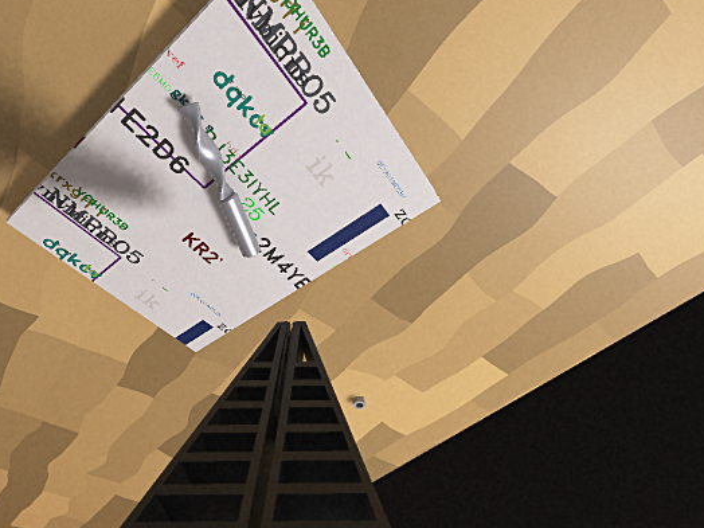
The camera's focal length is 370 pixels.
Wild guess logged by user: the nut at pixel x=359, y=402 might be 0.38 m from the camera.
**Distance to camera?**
~0.292 m.

